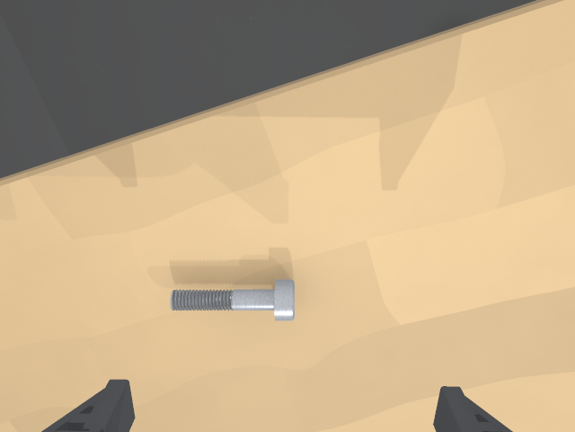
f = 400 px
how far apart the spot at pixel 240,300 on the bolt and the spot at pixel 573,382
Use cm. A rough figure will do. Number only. 19
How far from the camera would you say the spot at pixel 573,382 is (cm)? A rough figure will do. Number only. 22
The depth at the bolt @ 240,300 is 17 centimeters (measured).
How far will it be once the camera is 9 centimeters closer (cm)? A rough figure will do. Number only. 8
